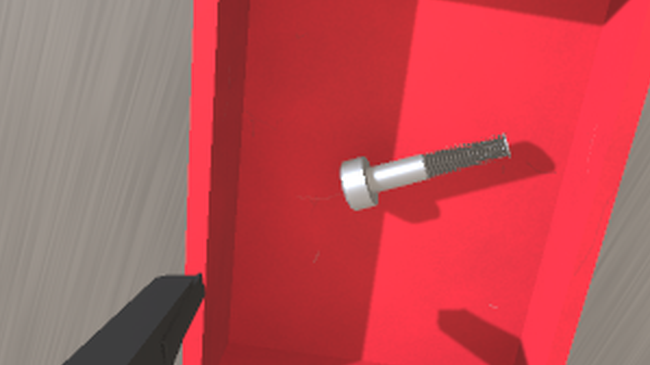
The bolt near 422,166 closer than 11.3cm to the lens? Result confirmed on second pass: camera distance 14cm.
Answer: no
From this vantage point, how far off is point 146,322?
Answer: 10.9cm
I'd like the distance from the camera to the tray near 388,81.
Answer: 14.2cm
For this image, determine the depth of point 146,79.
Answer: 15.3cm
